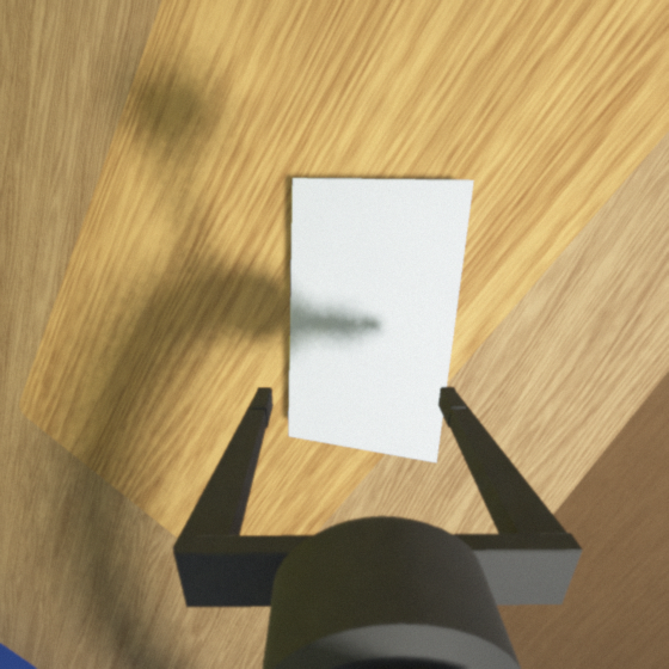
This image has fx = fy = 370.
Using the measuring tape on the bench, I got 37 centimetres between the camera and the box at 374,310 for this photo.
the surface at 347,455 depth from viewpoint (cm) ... 46.3
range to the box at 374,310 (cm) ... 37
